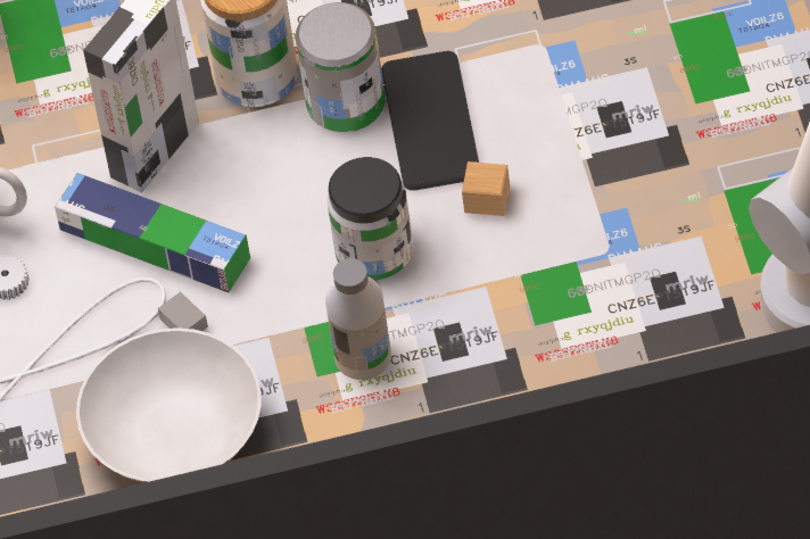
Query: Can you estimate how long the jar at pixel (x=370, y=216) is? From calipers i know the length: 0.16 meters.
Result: That's given as 0.16 meters.
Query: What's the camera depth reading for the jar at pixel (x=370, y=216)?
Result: 6.84 meters.
